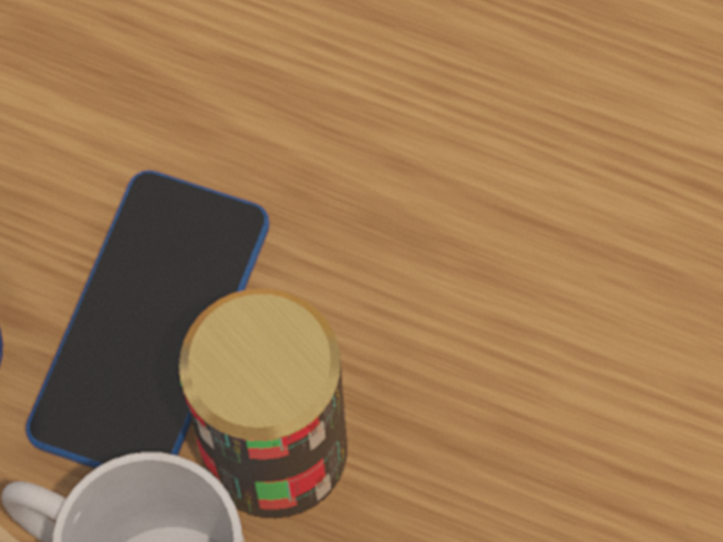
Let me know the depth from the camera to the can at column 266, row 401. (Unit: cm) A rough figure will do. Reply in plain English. Along the camera's viewing axis, the can at column 266, row 401 is 101 centimetres out.
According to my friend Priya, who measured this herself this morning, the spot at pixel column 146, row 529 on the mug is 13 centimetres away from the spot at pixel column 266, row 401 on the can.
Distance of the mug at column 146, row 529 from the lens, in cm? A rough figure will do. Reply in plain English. The distance from the camera to the mug at column 146, row 529 is 111 centimetres.
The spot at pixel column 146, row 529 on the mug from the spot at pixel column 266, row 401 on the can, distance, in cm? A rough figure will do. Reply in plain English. As the crow flies, the spot at pixel column 146, row 529 on the mug to the spot at pixel column 266, row 401 on the can is 13 centimetres.
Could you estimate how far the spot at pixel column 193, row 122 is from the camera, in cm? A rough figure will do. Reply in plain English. In camera coordinates, the spot at pixel column 193, row 122 has a depth of 120 centimetres.
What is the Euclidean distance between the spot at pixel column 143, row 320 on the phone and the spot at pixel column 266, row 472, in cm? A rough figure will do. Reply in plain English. Measured point to point, the spot at pixel column 143, row 320 on the phone and the spot at pixel column 266, row 472 are 13 centimetres apart.
